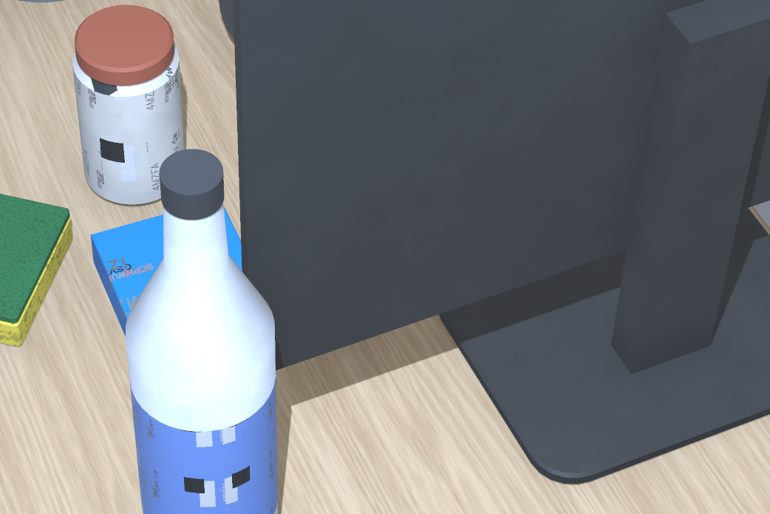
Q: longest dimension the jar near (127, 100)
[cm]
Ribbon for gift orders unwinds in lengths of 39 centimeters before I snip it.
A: 13 centimeters
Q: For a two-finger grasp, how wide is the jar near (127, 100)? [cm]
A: 7 centimeters
